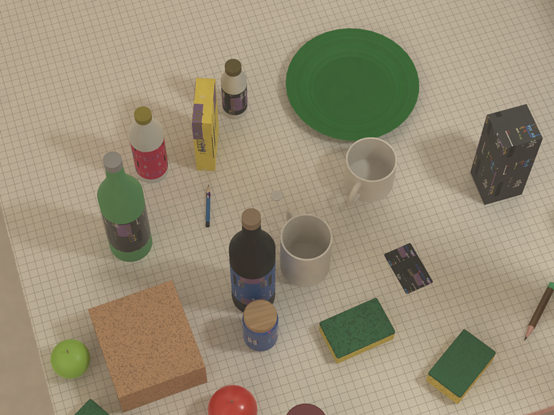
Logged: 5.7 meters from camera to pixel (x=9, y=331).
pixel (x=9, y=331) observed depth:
5.7 meters
